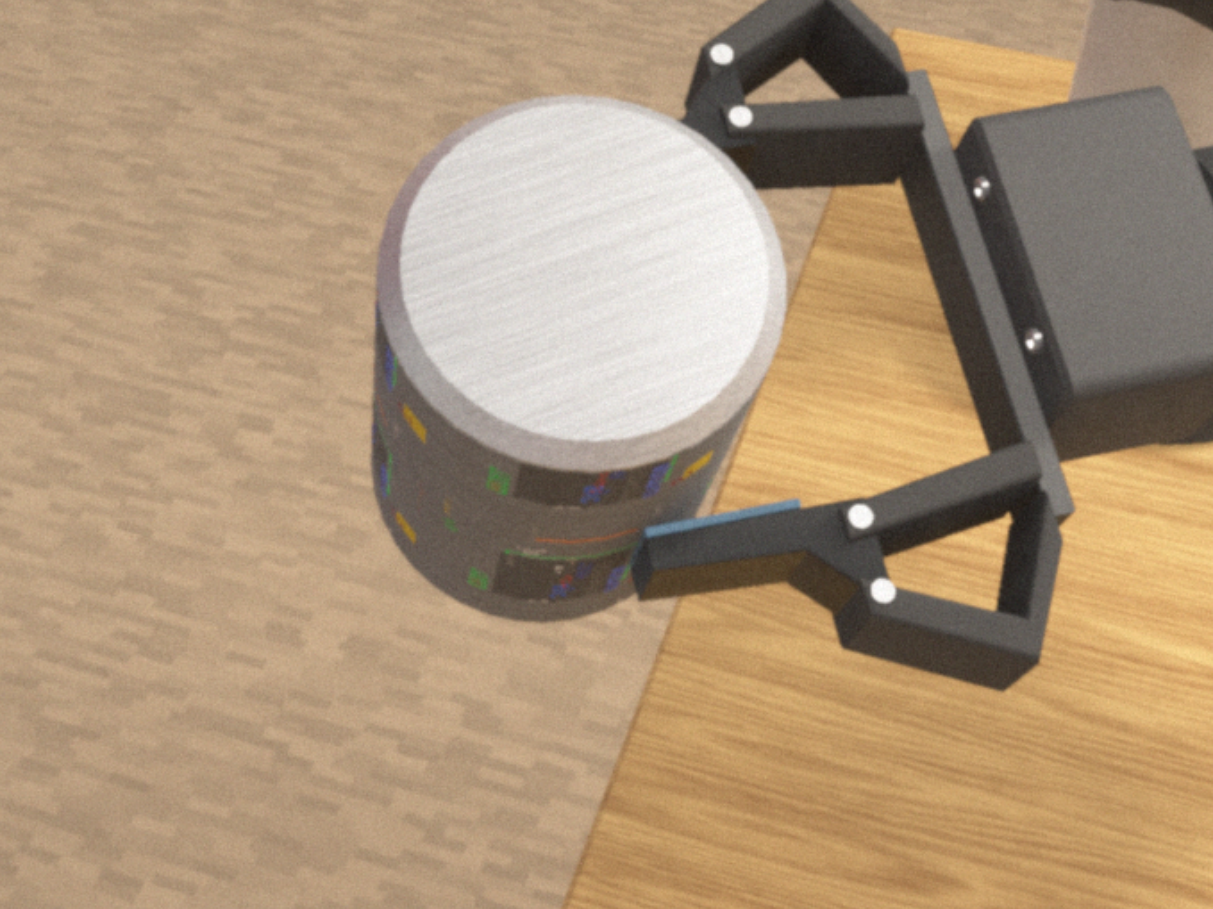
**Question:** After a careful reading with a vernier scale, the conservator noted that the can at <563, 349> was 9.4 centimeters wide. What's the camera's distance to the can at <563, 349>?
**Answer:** 48.9 centimeters

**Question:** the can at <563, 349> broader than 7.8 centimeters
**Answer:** yes

